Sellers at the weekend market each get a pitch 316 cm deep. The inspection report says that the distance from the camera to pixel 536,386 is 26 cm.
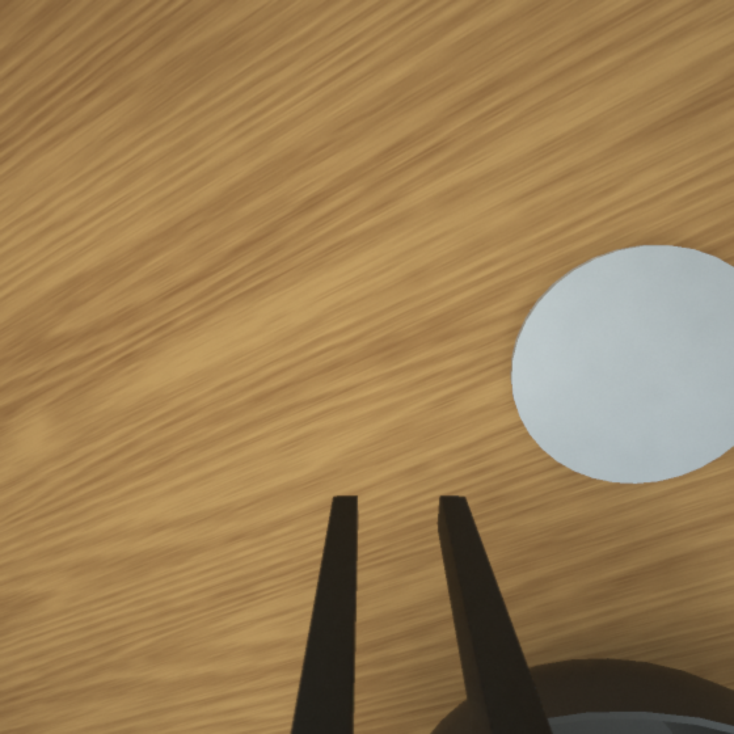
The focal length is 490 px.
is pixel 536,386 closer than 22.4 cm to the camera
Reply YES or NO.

NO

